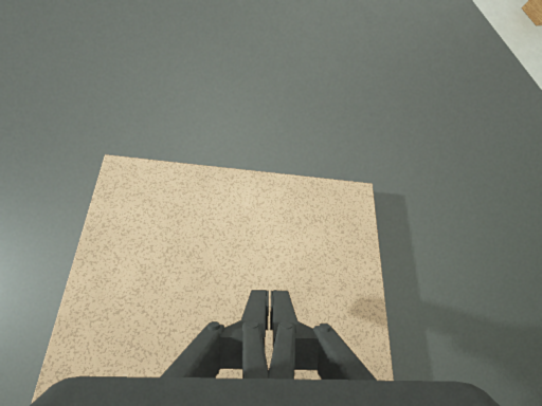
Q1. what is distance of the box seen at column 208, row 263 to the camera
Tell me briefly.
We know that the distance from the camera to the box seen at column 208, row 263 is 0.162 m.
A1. 0.162 m from the camera.

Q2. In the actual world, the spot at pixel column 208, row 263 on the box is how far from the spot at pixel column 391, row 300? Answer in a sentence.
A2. I get 0.131 m.

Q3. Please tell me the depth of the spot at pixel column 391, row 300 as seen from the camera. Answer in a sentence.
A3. The camera is 0.195 m from the spot at pixel column 391, row 300.

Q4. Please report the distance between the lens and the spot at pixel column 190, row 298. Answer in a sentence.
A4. The depth is 0.154 m.

